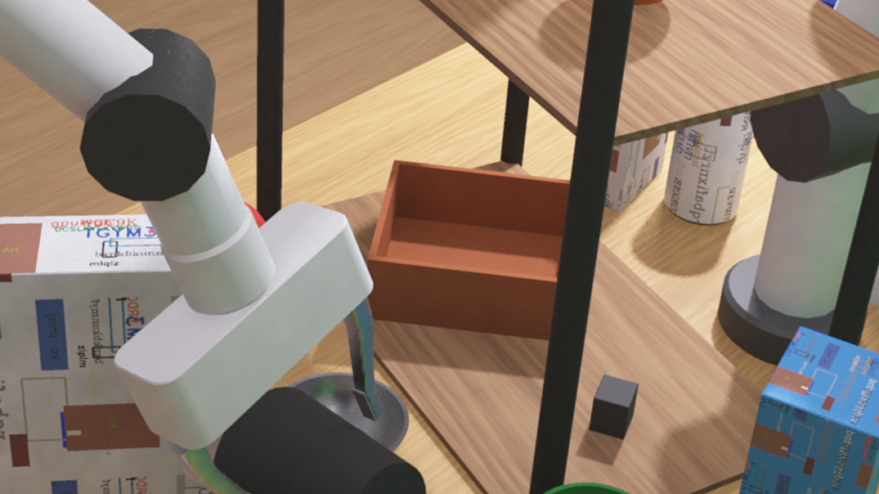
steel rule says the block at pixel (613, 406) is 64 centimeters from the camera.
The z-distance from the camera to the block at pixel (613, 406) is 64 centimeters.
